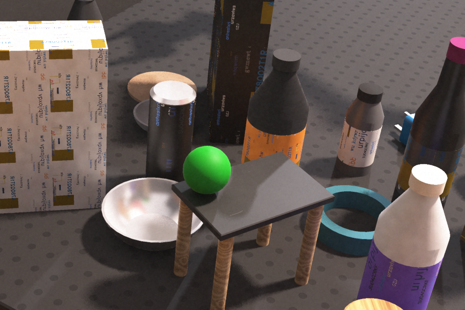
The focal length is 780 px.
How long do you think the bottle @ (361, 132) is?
123 mm

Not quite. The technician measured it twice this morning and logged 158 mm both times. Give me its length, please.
158 mm

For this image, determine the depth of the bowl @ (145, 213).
1168 mm

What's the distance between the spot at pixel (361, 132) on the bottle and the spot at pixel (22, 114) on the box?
536 mm

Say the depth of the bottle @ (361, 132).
1250 mm

